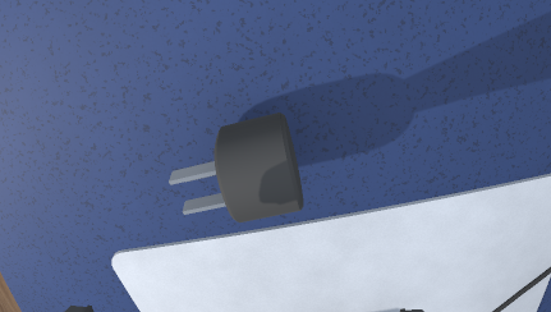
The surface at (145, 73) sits 135 millimetres from the camera.
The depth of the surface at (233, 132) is 128 millimetres.
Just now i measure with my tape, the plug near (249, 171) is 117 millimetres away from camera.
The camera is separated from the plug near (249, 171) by 117 millimetres.
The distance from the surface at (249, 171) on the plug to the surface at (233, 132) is 17 millimetres.
